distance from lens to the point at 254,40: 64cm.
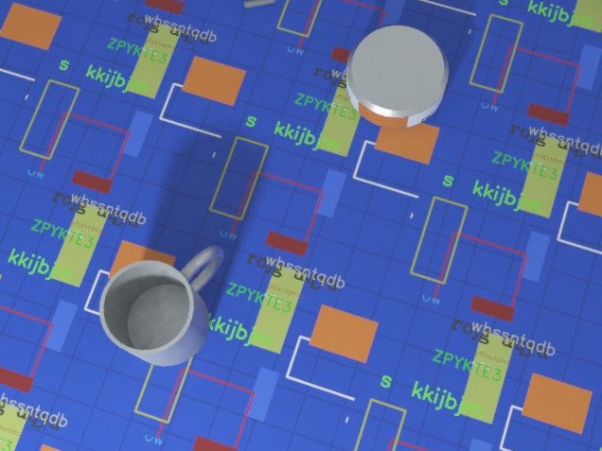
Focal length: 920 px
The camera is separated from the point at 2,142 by 63cm.
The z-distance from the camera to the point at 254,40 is 64cm.
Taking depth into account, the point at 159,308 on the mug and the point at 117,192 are 9cm apart.
